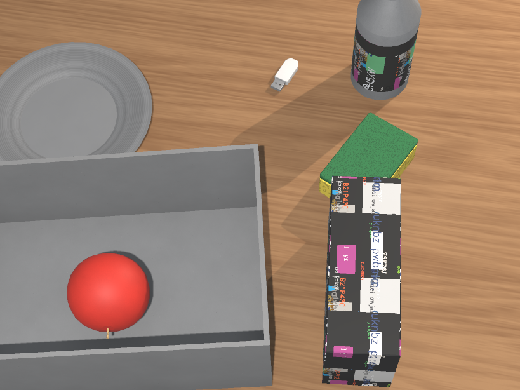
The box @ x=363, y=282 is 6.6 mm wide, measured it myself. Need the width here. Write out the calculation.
6.6 mm can't be right, so I'll go by the picture.
Depth ≈ 82.4 cm
Opposite edges: (326, 279), (400, 282)
Apparent size = √((400 − 326)² + (282 − 279)²) = 74 px
Focal length ≈ 920 px
Actual size = depth × apparent size ÷ focal length = 82.4 × 74 ÷ 920 = 6.6 cm
